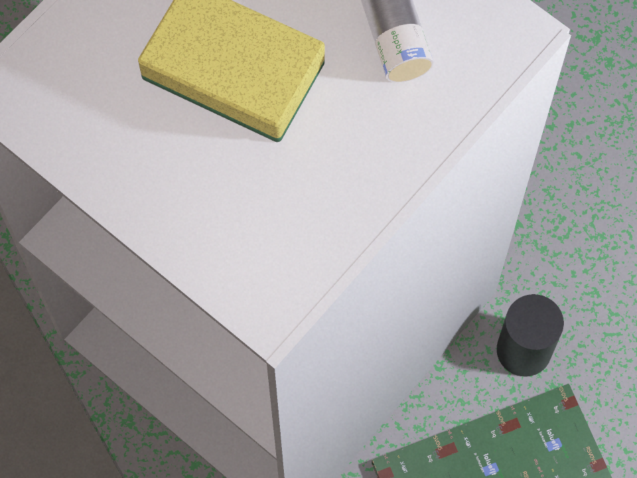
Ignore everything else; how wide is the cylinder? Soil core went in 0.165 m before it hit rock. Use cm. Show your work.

Depth ≈ 159.0 cm
Endpoints: (503, 324), (555, 345)
Size in the image = √((555 - 503)² + (345 - 324)²) = 56 px
Focal length ≈ 1760 px
True size = depth · size in the image / focal length = 159.0 · 56 / 1760 = 5.1 cm
